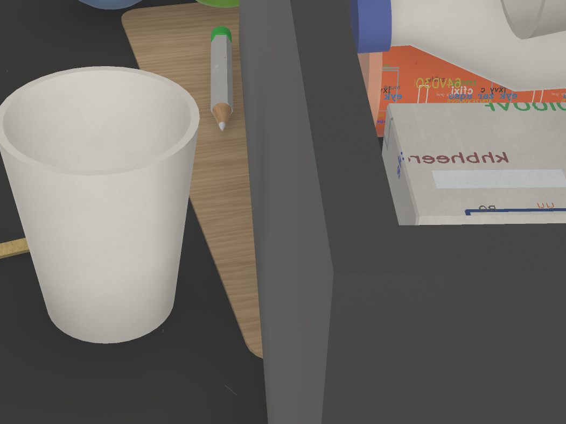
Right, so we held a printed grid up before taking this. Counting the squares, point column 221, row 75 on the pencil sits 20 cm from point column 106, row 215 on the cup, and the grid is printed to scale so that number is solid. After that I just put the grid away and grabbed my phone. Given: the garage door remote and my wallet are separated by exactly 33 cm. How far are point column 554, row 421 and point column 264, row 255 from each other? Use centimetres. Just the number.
19
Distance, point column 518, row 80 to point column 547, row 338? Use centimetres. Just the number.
25.2
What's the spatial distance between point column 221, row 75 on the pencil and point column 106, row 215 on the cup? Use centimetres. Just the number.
20
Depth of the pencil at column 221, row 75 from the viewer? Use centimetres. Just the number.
57.1
